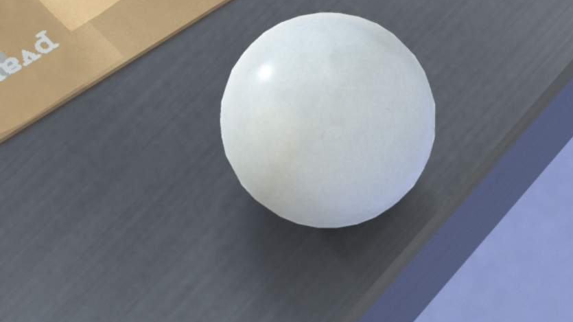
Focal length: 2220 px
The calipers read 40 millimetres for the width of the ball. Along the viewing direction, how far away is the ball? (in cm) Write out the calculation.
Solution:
True span: about 4.0 cm (your figure)
Edge pixels: (220, 120), (434, 120)
Span in pixels = 434 - 220 = 214 px
Distance from the camera = focal length * true span / span in pixels = 2220 * 4.0 / 214 = 41.5 cm
